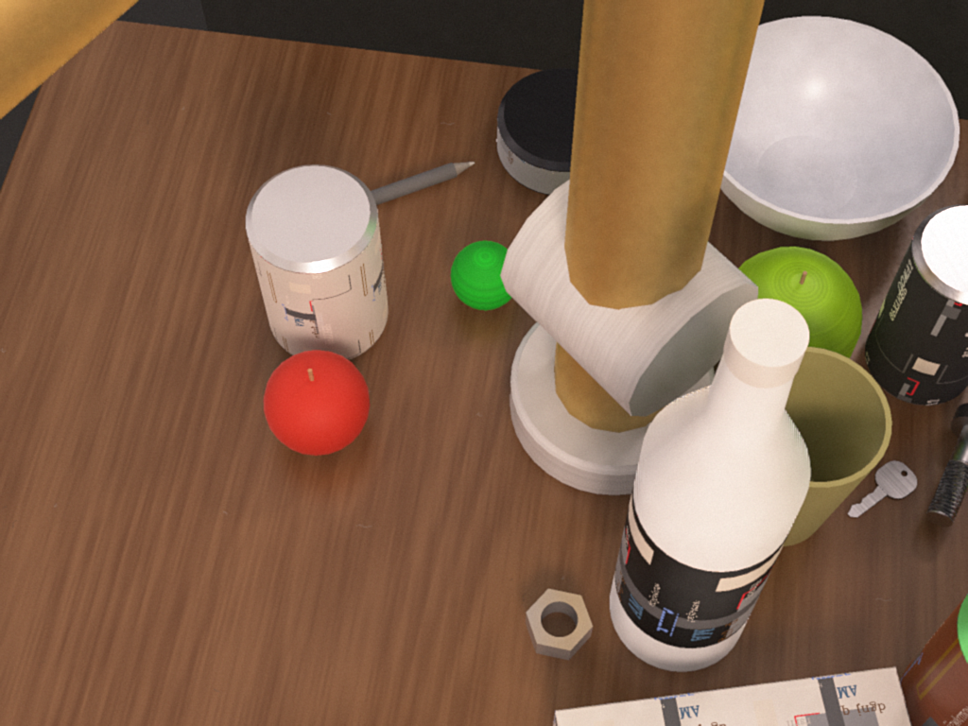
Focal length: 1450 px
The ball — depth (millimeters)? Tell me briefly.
Measured from the camera, the ball is 874 mm away.
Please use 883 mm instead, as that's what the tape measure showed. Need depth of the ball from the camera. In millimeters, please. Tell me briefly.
The ball is at a depth of 883 mm.
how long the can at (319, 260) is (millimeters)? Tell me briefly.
Along its longest axis, the can at (319, 260) measures 113 mm.
